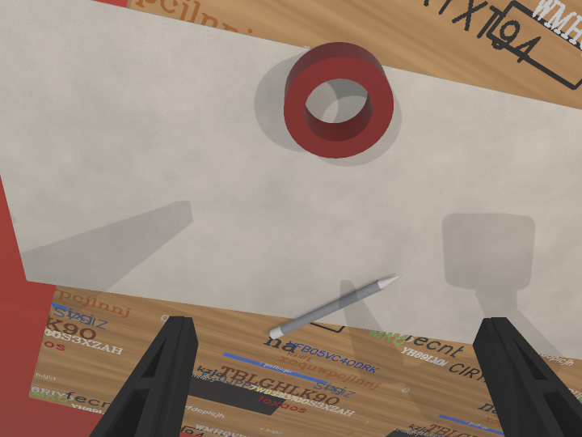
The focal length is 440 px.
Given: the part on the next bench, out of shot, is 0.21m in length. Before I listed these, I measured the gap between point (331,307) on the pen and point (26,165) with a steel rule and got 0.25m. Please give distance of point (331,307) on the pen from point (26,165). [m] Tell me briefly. According to the information above, 0.25m.
